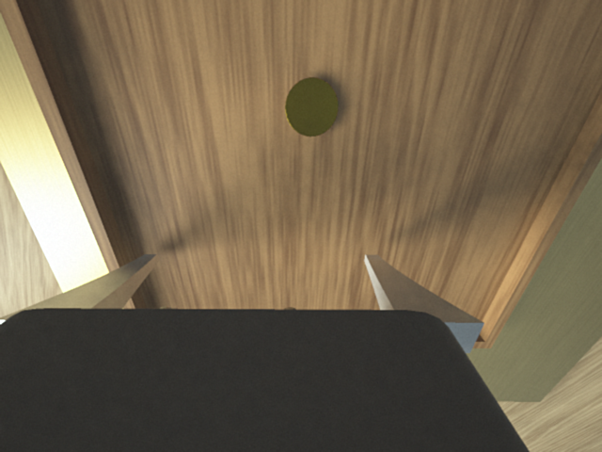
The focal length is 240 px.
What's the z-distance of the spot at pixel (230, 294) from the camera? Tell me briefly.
Its depth is about 135 millimetres.

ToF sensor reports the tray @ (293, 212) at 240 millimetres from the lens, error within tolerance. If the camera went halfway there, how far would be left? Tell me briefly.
It works out to 120 millimetres.

